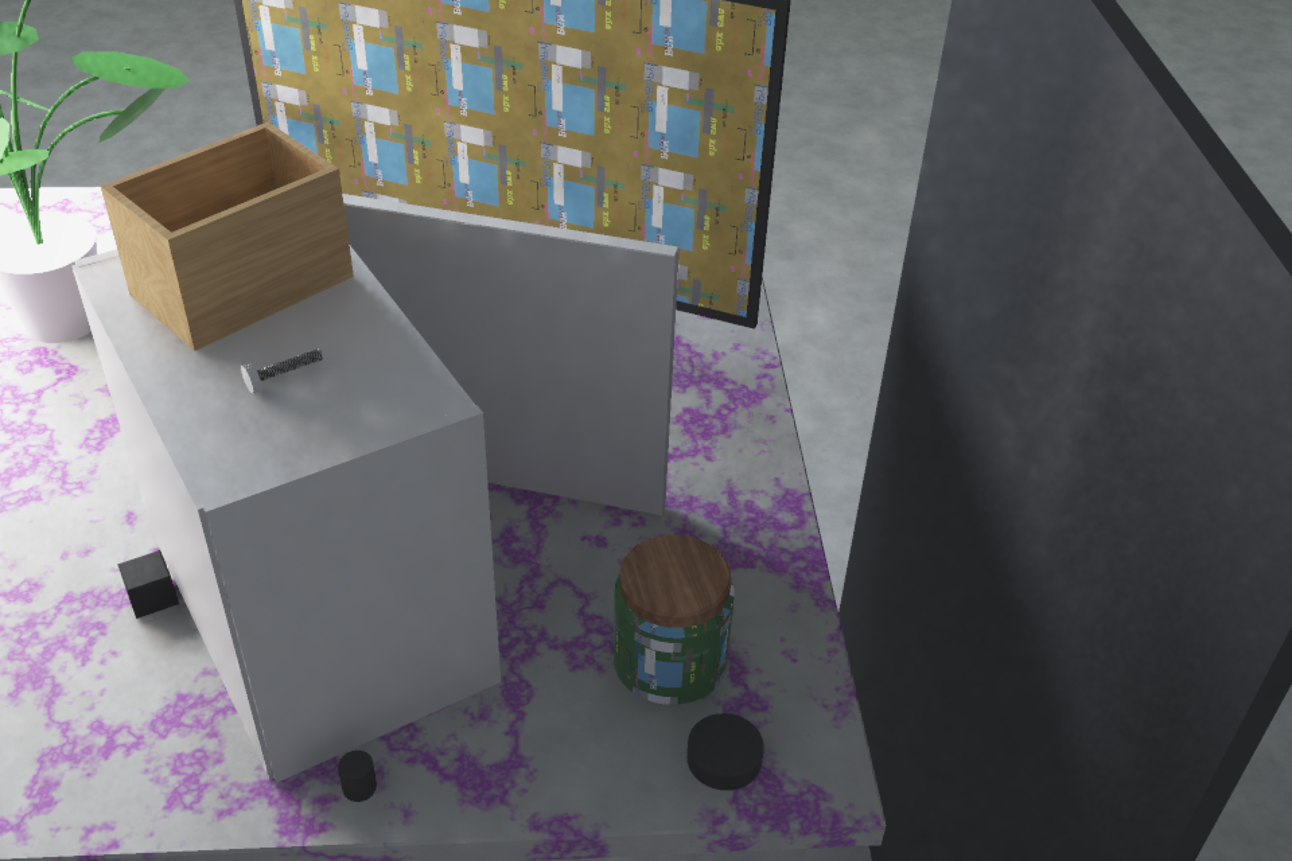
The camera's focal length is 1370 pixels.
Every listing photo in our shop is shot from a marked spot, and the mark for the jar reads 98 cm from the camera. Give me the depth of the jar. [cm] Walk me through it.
Depth ≈ 98.0 cm (given)
Answer: 98.0 cm
